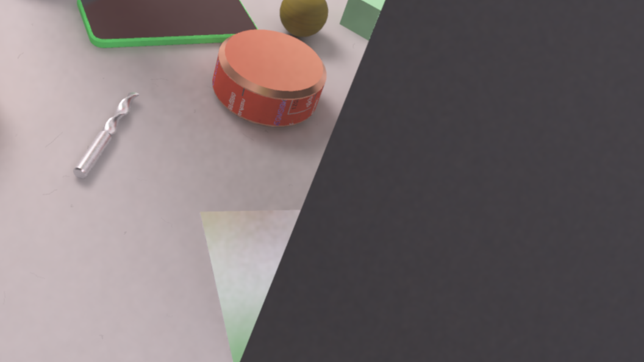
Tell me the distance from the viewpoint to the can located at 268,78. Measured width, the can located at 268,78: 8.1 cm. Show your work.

Physical span = 8.1 cm, as given
Edges: (216, 61), (320, 95)
Apparent span = √((320 - 216)² + (95 - 61)²) = 109 px
Focal length ≈ 700 px
Distance from the camera = focal length × physical span / apparent span = 700 × 8.1 / 109 = 52.0 cm
